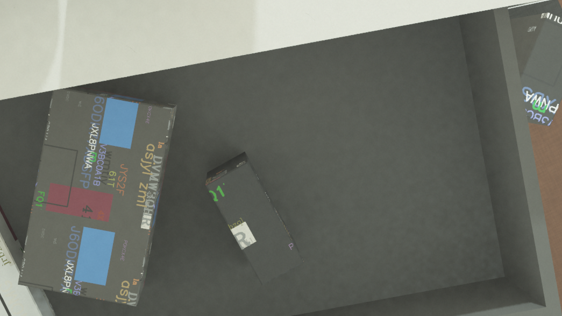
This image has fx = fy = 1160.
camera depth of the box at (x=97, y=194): 67 centimeters.
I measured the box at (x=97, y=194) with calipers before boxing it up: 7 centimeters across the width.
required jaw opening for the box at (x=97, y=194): 7 centimeters.
